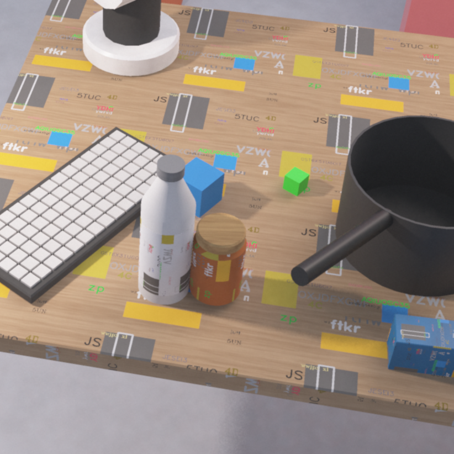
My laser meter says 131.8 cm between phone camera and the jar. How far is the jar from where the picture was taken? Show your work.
Distance from the camera: about 131.8 cm (given)
No estimate is needed, so the answer is 131.8 cm.
